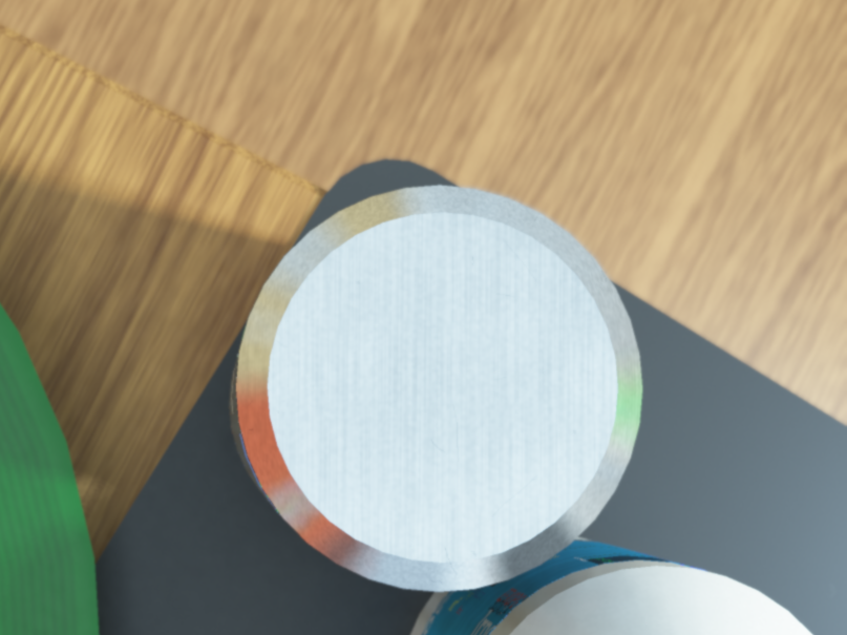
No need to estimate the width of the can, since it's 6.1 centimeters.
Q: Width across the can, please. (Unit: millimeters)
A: 61 millimeters wide.
